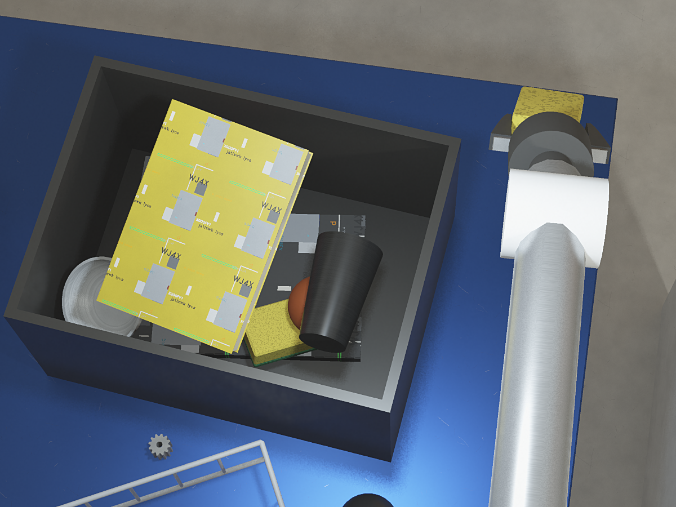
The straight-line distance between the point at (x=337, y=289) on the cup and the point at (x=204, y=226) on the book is 0.15 m.
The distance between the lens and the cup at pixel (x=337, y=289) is 1.68 m.
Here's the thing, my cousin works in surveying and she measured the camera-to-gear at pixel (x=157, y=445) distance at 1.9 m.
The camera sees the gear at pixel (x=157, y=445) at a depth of 1.9 m.
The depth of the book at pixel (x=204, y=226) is 1.75 m.
